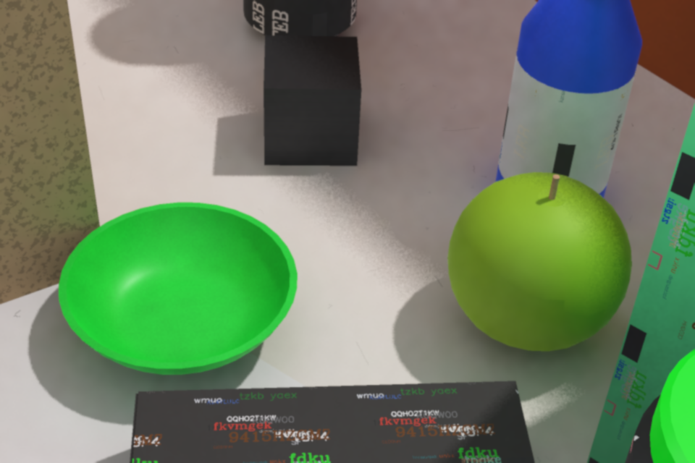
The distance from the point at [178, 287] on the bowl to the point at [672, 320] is 205 millimeters.
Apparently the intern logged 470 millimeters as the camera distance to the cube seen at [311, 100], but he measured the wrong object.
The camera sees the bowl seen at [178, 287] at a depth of 464 millimeters.
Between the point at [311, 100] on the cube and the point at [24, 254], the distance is 144 millimeters.
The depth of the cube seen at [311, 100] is 509 millimeters.
